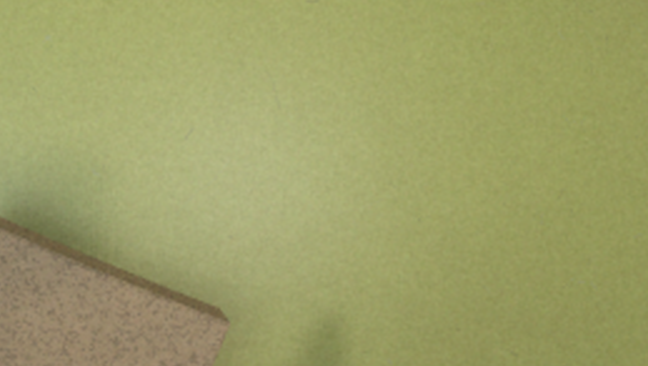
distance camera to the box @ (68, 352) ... 14.2 centimeters
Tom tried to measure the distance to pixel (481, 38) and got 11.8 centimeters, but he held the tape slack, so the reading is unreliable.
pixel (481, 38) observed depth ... 20 centimeters
